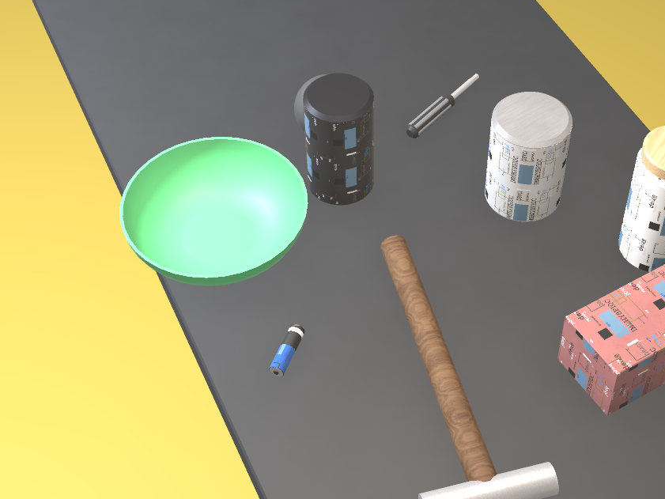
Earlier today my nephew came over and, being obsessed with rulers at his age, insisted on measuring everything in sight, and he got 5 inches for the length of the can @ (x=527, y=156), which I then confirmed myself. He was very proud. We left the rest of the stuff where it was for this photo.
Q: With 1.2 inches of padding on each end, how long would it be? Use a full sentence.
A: It works out to 7.4 inches.
